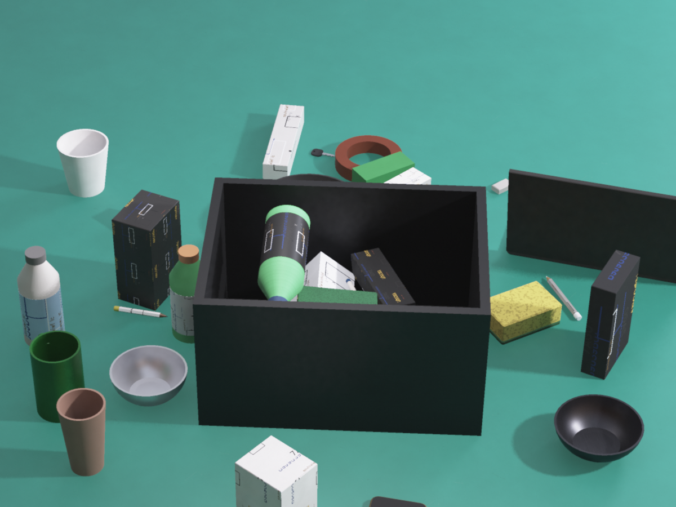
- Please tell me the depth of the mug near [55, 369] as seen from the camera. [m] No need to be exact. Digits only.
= 2.4
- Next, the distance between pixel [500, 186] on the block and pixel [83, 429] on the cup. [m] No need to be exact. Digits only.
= 0.9
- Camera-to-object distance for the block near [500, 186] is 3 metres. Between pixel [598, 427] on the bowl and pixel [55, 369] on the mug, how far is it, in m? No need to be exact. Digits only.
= 0.8
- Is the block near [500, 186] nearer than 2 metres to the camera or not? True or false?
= False.
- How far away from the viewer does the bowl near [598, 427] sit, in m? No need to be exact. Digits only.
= 2.5
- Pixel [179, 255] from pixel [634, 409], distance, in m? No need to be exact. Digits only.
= 0.7
